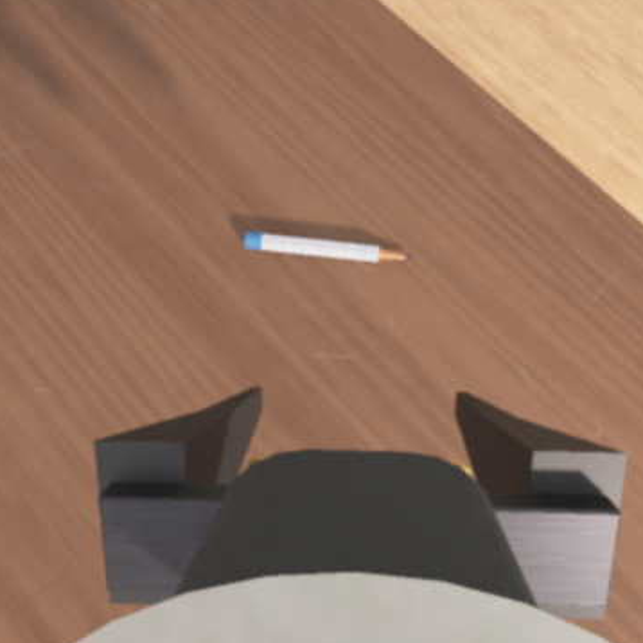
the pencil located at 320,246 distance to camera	10.9 in
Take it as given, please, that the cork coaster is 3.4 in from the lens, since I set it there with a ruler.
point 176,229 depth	11.4 in
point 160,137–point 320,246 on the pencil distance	5.1 in
